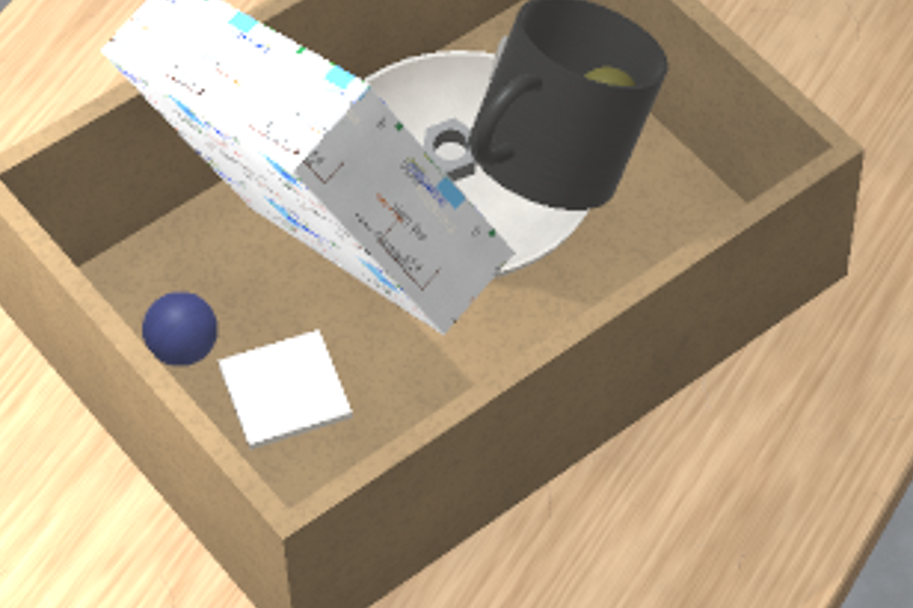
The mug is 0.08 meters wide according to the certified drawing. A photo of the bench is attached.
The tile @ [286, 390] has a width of 0.05 meters.
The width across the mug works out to 0.08 meters.
